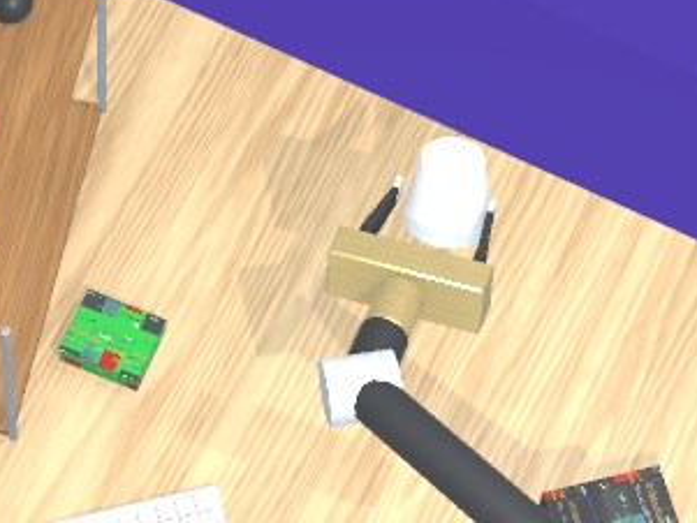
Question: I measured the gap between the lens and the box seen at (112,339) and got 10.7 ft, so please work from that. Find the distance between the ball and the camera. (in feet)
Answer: 10.3 ft

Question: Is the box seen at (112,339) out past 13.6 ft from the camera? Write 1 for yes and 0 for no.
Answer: 0

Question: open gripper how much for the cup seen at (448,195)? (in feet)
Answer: 0.2 ft

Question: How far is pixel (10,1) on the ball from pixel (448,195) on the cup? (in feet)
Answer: 1.4 ft

